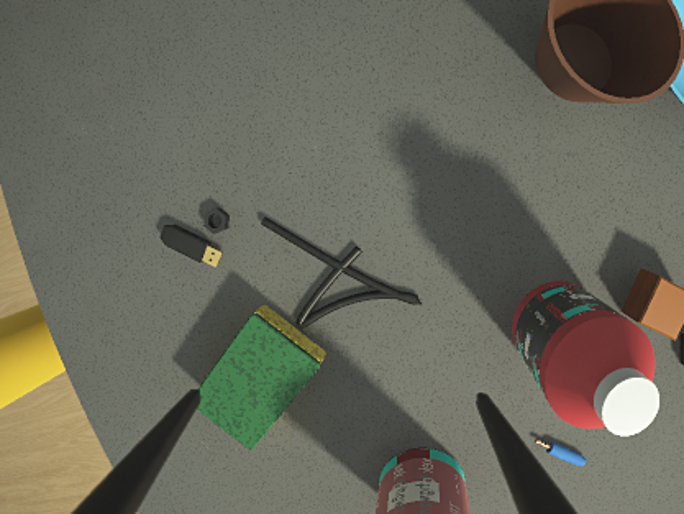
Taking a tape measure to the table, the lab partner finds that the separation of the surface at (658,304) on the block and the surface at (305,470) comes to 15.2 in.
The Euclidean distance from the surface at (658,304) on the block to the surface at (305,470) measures 15.2 in.
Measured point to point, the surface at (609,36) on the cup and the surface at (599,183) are 5.4 in apart.
